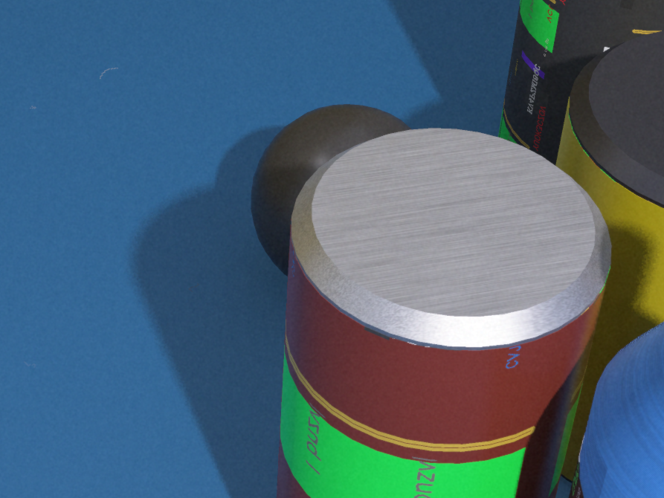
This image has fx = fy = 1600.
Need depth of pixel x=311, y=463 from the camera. 34.6 centimetres
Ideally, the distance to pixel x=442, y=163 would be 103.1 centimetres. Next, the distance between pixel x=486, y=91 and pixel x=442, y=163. 22.9 centimetres
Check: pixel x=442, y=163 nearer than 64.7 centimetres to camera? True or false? true
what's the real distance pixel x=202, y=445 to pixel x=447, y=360 14.5 centimetres
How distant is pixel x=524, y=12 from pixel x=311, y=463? 18.1 centimetres
